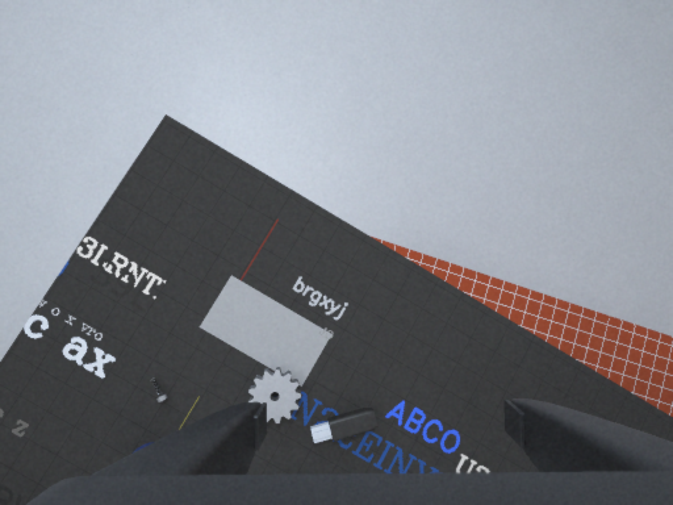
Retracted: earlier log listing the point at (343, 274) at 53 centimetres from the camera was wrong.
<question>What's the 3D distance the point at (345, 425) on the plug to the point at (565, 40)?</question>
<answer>about 127.8 centimetres</answer>
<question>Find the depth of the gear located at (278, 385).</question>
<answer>about 37 centimetres</answer>
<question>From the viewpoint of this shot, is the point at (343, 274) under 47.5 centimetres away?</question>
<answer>yes</answer>
